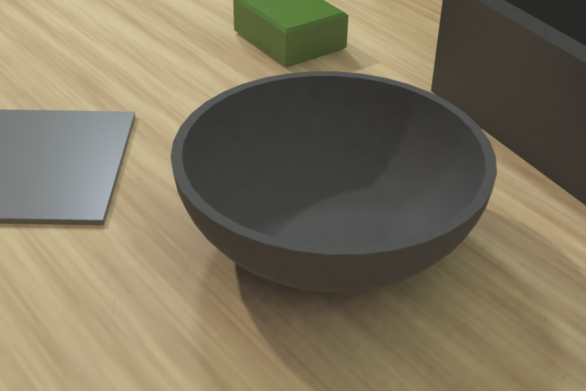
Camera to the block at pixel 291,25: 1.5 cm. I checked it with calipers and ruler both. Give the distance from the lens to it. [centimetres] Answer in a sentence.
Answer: That 1.5 cm doesn't fit this picture. I'd estimate 32.8 cm.
